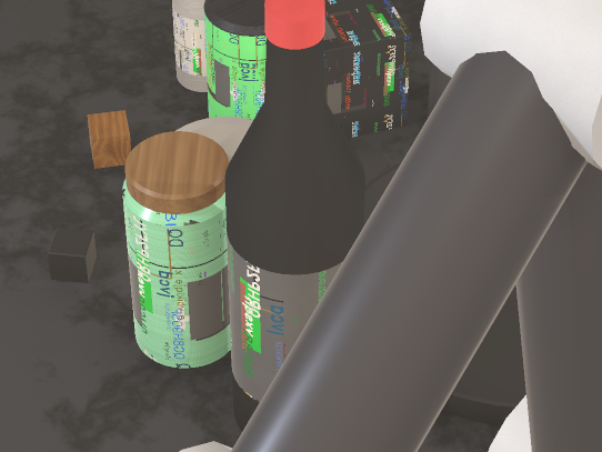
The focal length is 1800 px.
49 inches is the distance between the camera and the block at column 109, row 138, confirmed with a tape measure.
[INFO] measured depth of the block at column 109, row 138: 49 inches.
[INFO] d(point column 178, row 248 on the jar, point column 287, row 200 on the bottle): 4.9 inches.
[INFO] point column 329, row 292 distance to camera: 24.5 inches.
